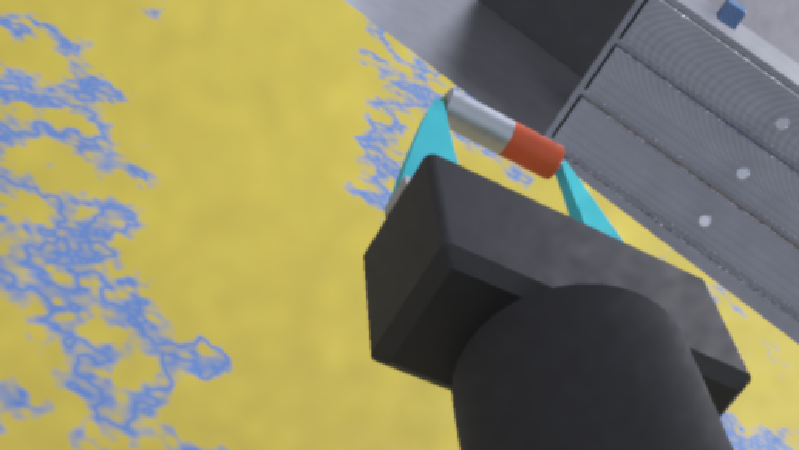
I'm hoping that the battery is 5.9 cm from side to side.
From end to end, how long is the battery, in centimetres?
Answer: 5 cm
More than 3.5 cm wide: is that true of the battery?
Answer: nope
